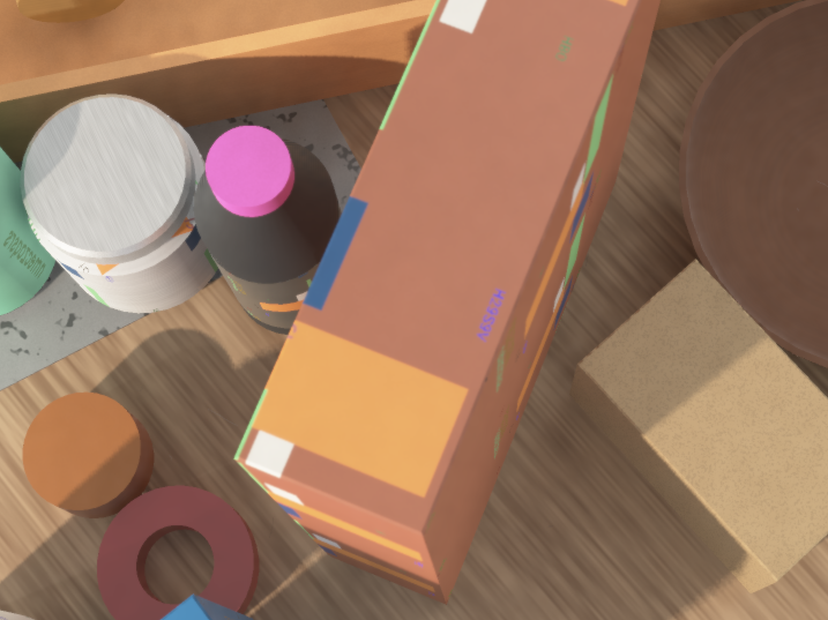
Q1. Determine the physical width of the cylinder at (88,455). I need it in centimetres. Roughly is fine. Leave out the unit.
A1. 5

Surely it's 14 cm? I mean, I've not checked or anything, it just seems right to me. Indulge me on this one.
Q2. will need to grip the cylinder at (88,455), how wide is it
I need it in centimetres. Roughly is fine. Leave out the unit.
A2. 5

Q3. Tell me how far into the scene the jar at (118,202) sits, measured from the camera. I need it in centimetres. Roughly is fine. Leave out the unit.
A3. 70

